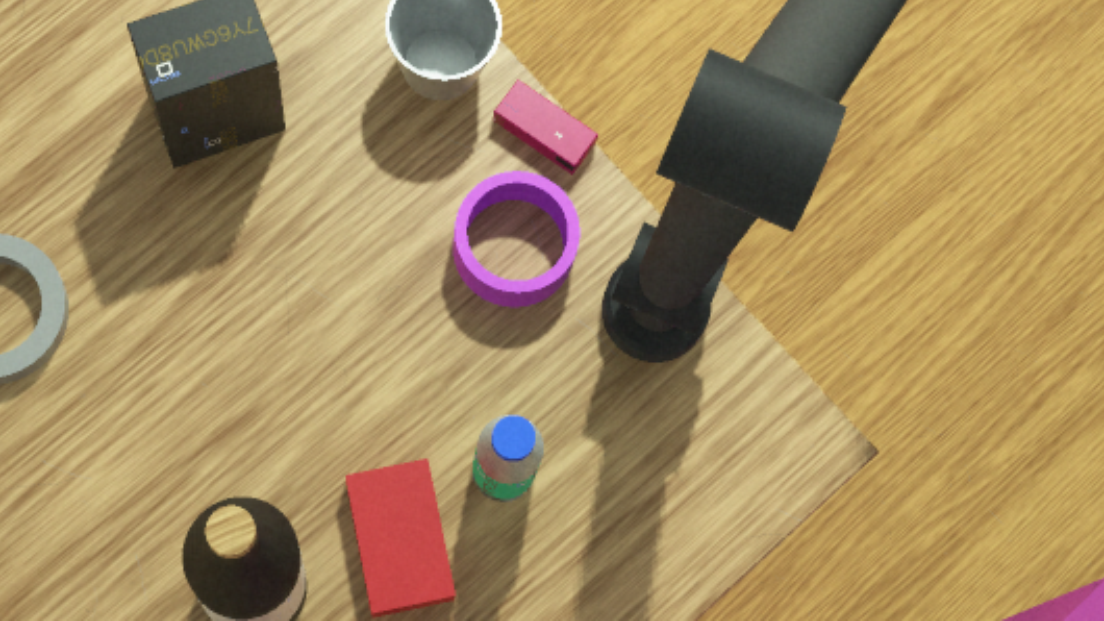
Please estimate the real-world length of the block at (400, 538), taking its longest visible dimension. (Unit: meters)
0.1 meters

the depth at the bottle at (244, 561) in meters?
1.47 meters

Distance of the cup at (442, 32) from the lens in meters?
1.86 meters

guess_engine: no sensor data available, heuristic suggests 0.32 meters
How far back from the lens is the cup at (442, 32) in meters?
1.86 meters

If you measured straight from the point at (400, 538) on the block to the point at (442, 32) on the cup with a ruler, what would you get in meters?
0.4 meters

